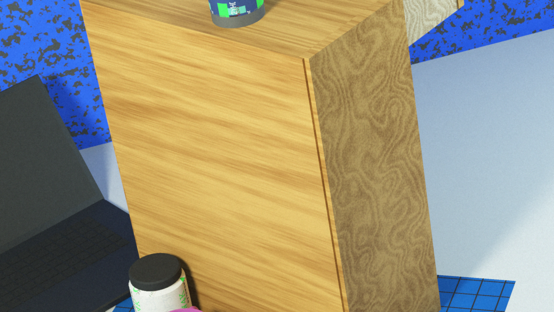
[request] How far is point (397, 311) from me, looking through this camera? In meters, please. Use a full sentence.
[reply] The z-distance from the camera to point (397, 311) is 2.17 m.
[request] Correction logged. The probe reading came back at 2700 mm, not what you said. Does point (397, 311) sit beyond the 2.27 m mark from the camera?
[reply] yep
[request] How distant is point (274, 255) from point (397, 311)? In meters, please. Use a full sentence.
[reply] Measured in 3D, the distance from point (397, 311) to point (274, 255) is 0.23 m.
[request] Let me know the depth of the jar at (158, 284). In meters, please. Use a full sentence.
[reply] Seen from the camera, the jar at (158, 284) lies at a depth of 2.75 m.
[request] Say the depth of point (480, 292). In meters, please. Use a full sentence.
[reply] In camera coordinates, point (480, 292) has a depth of 2.82 m.
